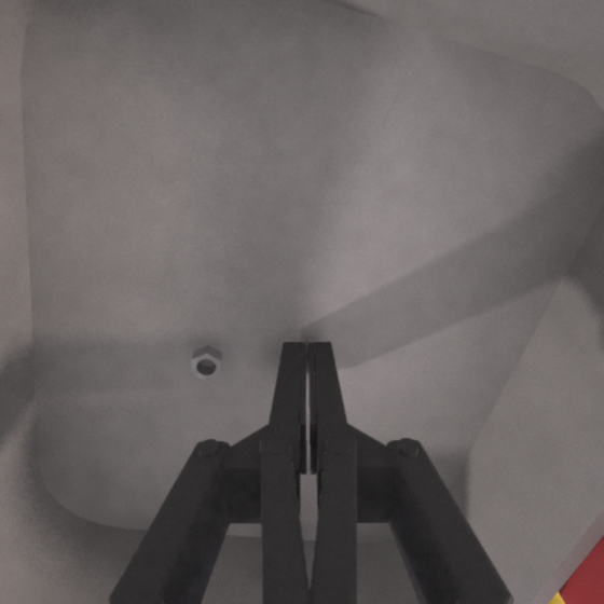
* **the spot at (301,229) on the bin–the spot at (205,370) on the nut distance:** 5.8 cm.
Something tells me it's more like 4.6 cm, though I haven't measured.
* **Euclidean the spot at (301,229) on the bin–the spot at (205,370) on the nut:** 5.8 cm.
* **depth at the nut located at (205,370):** 14.1 cm.
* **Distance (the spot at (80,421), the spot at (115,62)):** 11.6 cm.
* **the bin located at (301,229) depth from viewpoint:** 12.5 cm.
